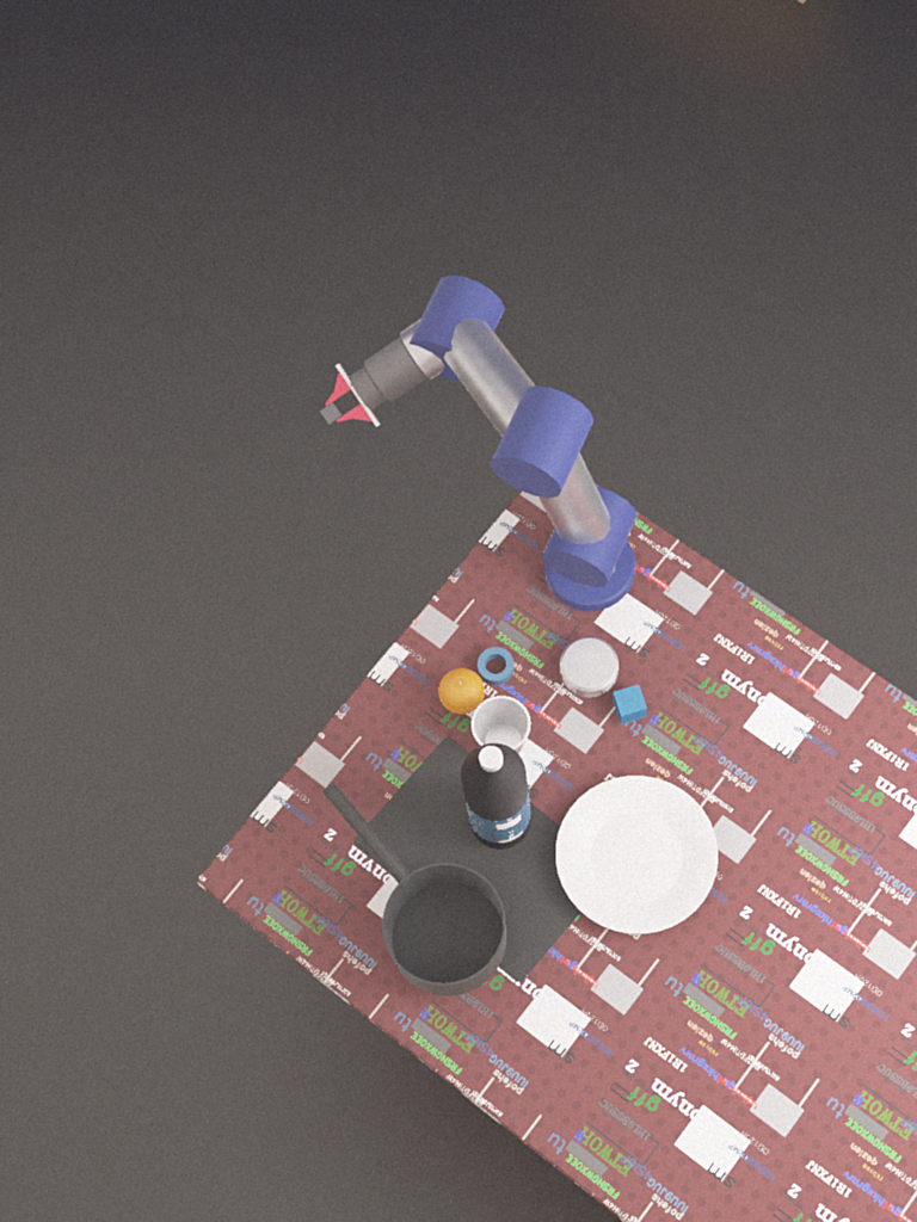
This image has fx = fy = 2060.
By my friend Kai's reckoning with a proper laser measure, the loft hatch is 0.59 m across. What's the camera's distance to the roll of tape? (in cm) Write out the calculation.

Actual size: about 5.1 cm
Opposite edges: (478, 665), (512, 665)
Size in the image = 512 - 478 = 34 px
Depth = focal length * actual size / size in the image = 2060 * 5.1 / 34 = 309.0 cm
